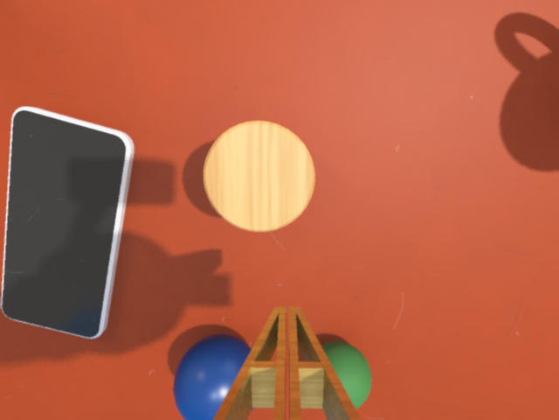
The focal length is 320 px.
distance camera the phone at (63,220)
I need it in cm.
about 20.5 centimeters
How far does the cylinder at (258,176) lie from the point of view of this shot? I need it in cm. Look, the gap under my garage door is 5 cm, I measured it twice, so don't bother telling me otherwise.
about 13.5 centimeters
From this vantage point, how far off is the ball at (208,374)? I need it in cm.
about 18.6 centimeters
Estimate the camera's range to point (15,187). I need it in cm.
about 20 centimeters
